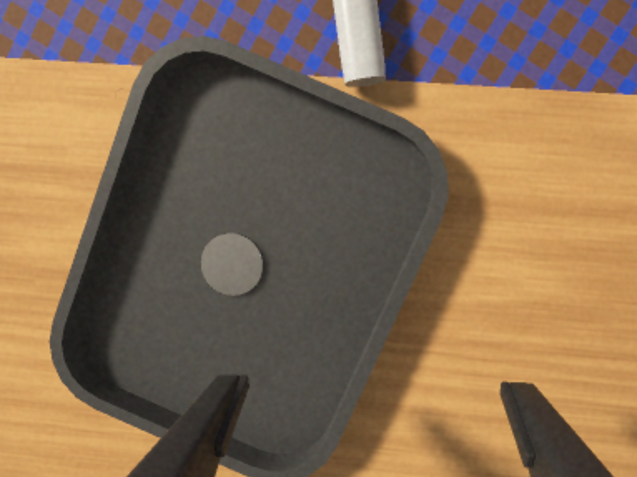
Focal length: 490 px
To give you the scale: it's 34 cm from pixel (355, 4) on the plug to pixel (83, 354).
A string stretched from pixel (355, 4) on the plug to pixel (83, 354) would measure 34 cm.
